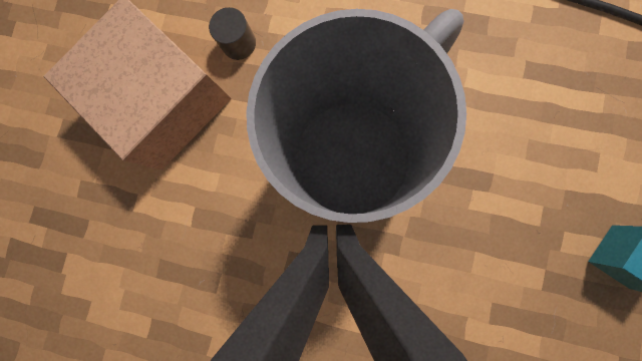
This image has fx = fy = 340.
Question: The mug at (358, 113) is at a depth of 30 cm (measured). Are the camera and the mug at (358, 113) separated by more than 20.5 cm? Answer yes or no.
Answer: yes

